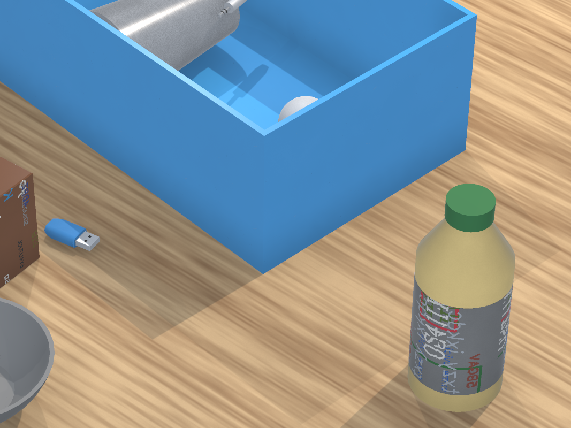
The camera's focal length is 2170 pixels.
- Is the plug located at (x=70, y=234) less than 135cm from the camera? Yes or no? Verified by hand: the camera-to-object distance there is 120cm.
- Yes
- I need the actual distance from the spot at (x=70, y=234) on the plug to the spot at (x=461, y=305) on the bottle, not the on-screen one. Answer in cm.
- ~25cm
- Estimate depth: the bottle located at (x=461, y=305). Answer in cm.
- ~106cm
